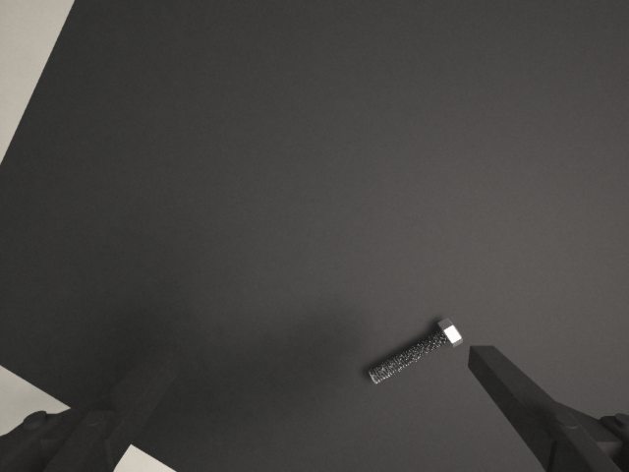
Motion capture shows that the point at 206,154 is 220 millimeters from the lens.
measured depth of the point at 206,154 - 220 millimeters
